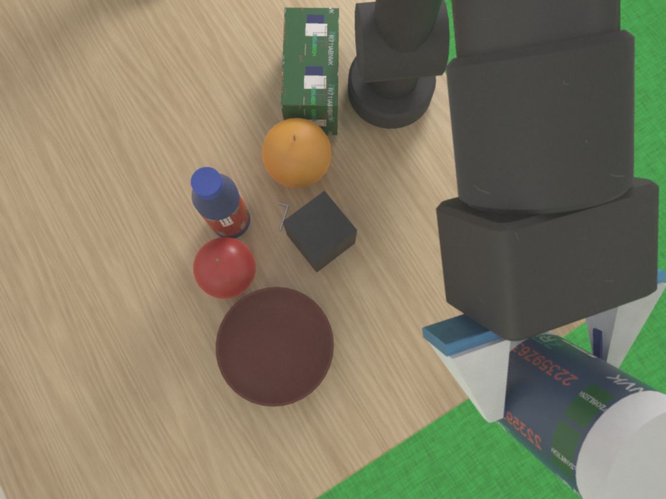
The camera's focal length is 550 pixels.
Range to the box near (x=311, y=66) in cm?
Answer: 62.9 centimetres
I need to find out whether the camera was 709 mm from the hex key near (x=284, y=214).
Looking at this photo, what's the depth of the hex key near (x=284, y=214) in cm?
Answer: 66.5 centimetres
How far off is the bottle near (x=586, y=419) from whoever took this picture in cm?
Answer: 22.8 centimetres
